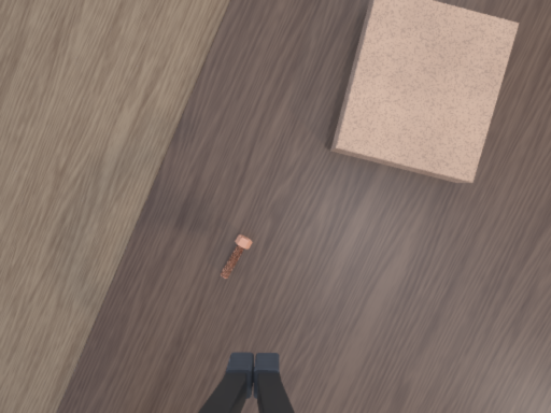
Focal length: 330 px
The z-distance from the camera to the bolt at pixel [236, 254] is 379 mm.
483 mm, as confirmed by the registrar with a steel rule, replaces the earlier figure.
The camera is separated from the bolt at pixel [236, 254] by 483 mm.
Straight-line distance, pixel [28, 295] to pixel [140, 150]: 875 mm.
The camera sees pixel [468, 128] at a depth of 445 mm.
